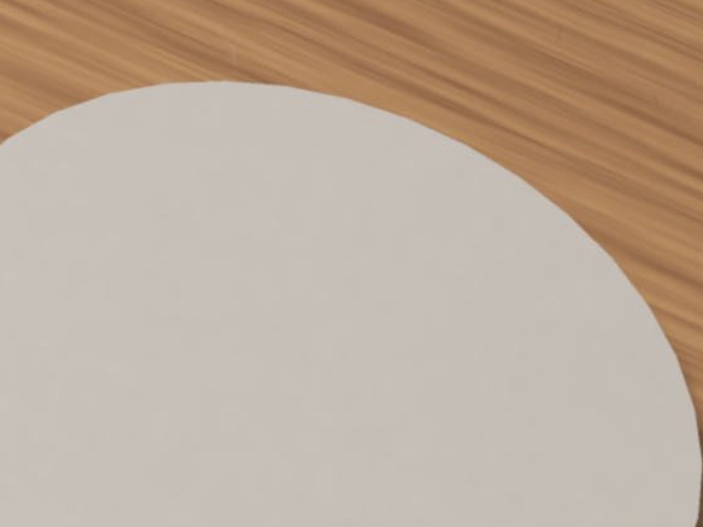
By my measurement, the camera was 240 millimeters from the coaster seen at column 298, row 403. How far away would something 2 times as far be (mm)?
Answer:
480 millimeters
